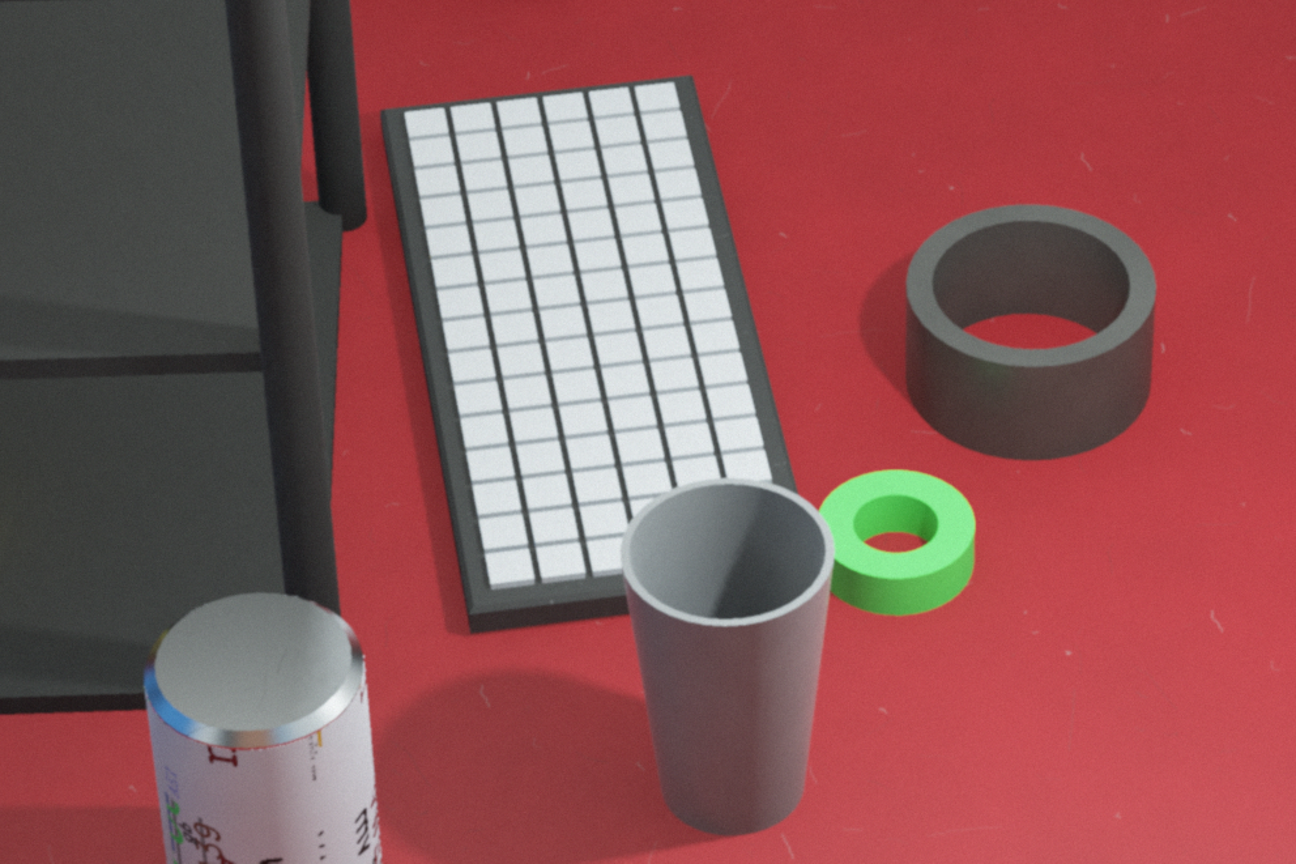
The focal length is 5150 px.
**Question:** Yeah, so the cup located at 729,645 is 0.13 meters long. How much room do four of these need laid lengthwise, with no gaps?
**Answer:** 0.52 meters.

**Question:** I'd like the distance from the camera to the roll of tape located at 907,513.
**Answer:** 1.98 meters.

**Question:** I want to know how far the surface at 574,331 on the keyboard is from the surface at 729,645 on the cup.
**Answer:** 0.29 meters.

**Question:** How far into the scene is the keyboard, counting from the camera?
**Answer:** 2.05 meters.

